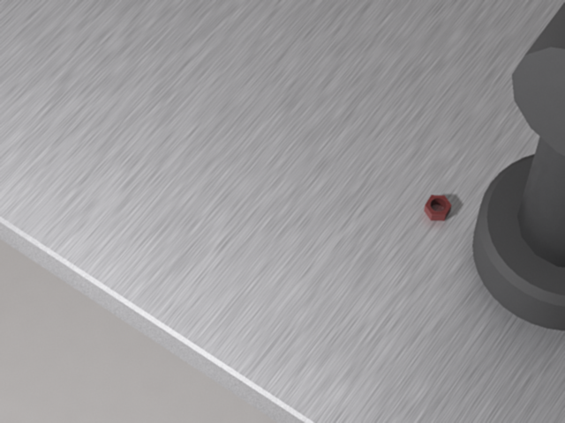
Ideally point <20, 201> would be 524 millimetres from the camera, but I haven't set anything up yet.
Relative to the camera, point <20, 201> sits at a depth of 762 millimetres.
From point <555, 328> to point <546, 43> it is 204 millimetres.
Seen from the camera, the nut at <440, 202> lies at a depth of 757 millimetres.
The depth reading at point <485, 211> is 716 millimetres.
